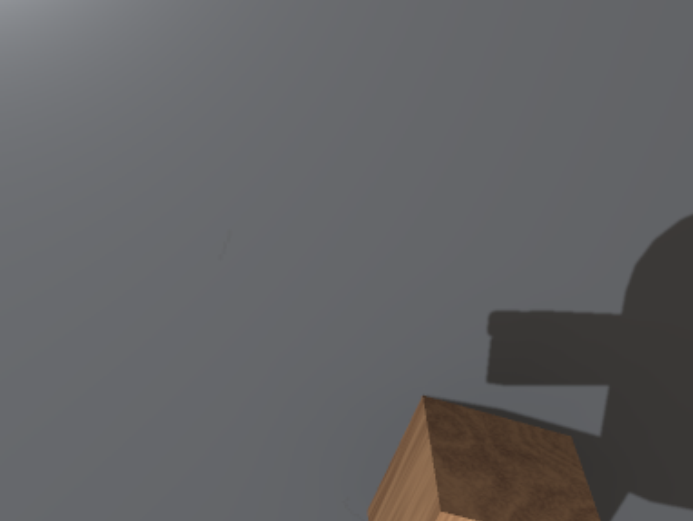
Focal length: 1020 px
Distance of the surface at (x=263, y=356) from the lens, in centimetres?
22 centimeters.
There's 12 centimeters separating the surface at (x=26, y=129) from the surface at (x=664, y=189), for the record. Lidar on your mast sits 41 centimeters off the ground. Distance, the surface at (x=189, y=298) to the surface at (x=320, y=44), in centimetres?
5.9 centimeters.
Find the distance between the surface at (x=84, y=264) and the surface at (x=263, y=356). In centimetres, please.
4.2 centimeters.
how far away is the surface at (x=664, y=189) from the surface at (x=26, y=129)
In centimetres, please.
12 centimeters.
